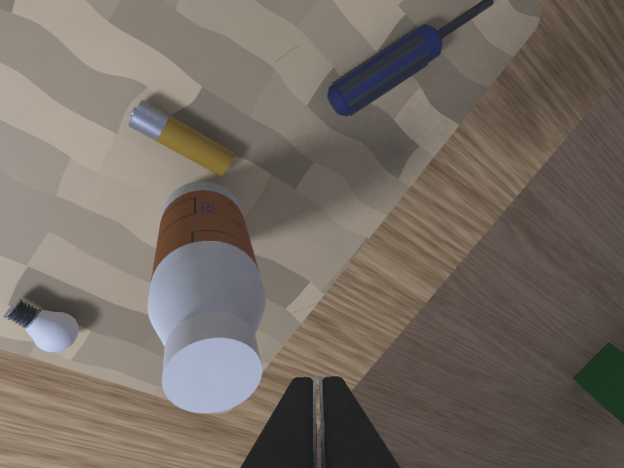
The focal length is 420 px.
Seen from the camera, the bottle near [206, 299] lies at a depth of 13.8 centimetres.
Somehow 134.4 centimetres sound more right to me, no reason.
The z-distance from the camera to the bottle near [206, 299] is 13.8 centimetres.
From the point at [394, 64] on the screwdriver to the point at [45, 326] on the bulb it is 22.7 centimetres.
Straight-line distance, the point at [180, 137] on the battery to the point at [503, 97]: 19.1 centimetres.
